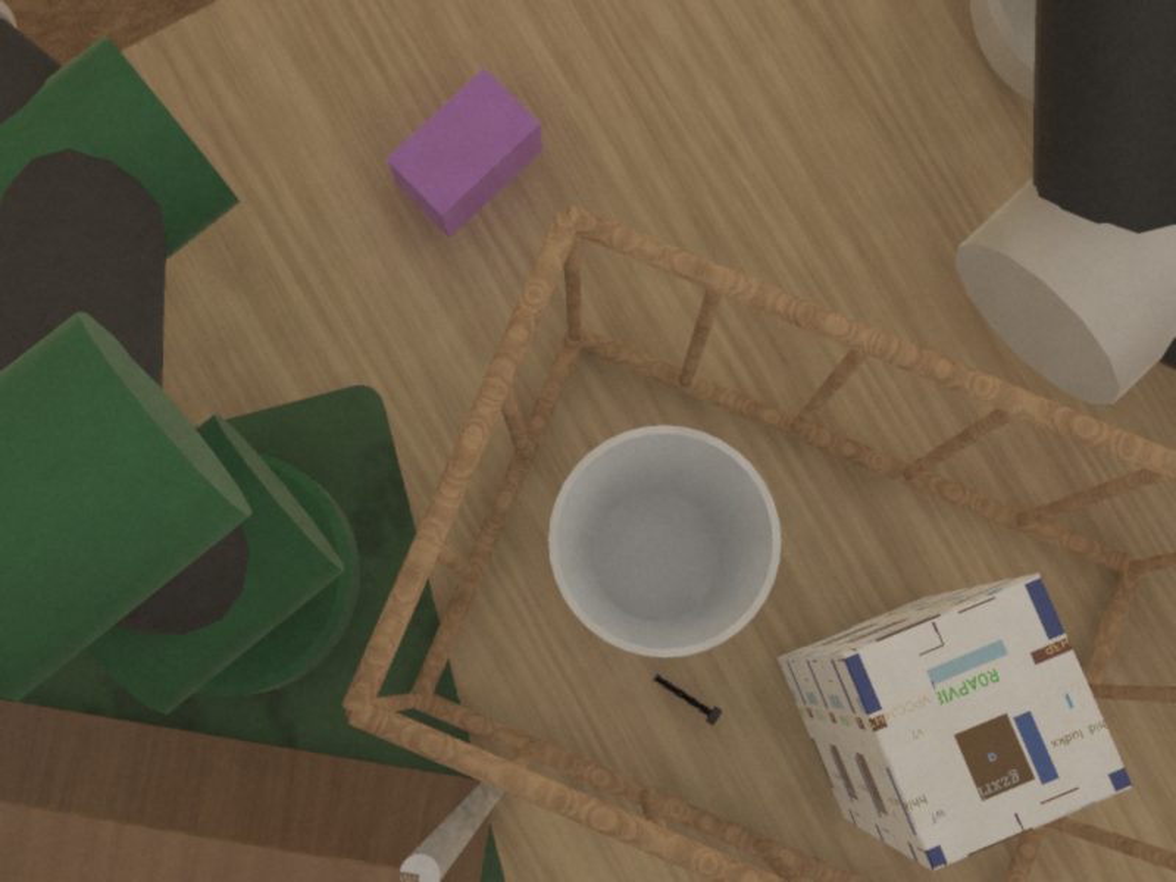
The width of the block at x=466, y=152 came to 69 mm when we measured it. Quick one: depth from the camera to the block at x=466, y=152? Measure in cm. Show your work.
True span = 6.9 cm (as stated)
Edges: (415, 201), (518, 103)
Span in the image = √((518 - 415)² + (201 - 103)²) = 142 px
Focal length ≈ 1670 px
Depth = focal length × true span / span in the image = 1670 × 6.9 / 142 = 81.1 cm
